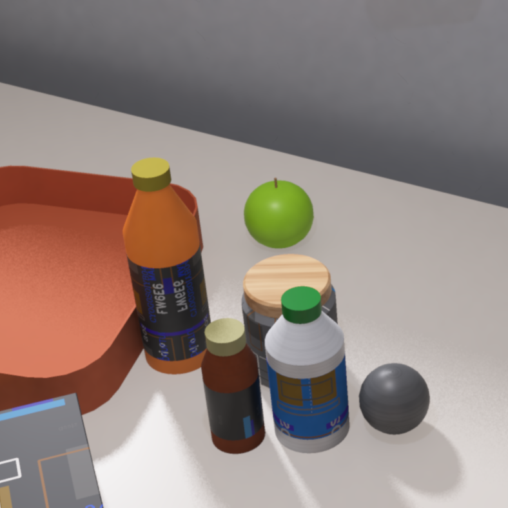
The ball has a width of 55 mm.
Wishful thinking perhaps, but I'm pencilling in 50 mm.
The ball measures 55 mm across.
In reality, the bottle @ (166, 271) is 59 mm wide.
